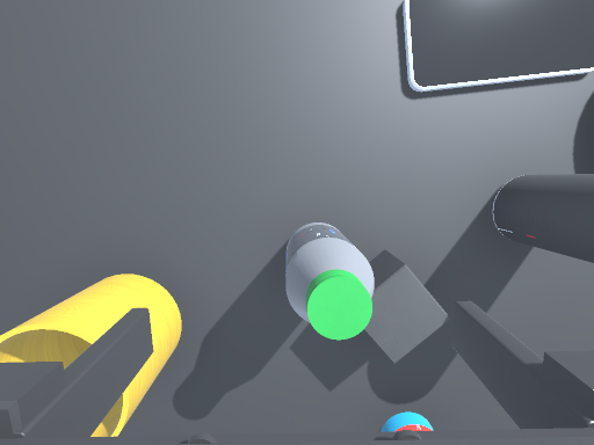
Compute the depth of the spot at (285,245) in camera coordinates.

271 millimeters

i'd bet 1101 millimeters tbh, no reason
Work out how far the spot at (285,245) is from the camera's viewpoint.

271 millimeters

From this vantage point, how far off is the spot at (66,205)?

263 millimeters

